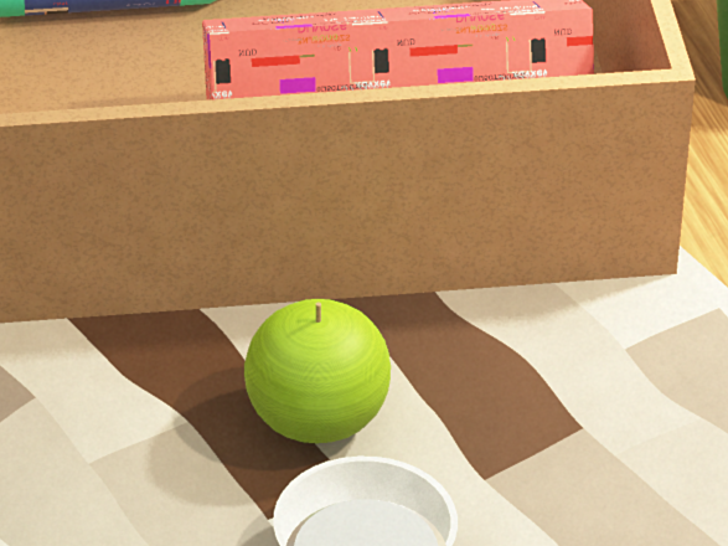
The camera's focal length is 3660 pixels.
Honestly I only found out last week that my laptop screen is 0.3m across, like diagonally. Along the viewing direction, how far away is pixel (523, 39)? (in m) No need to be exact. around 1.8m
